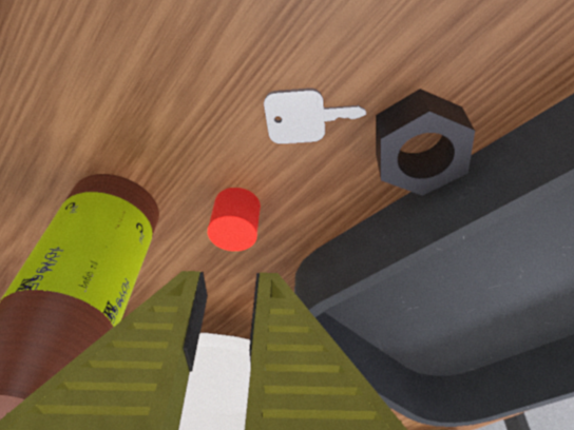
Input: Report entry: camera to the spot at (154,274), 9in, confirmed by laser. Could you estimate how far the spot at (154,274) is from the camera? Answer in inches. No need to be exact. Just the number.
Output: 9
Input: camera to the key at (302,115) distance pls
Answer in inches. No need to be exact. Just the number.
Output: 6
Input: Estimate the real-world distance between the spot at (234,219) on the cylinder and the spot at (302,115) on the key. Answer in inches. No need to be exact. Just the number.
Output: 2
